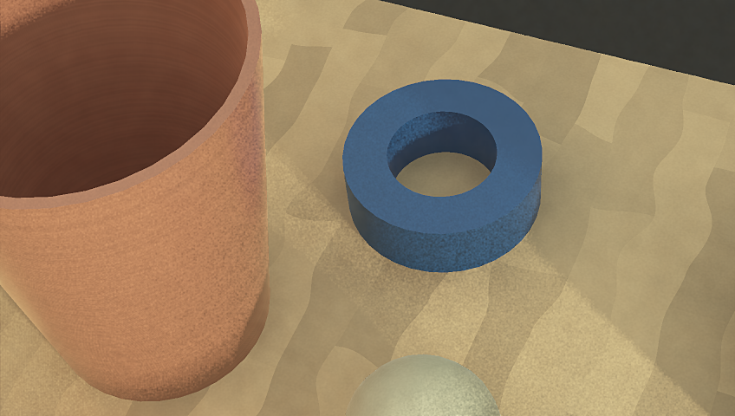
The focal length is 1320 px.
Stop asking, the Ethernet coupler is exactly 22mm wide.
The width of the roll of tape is 56mm.
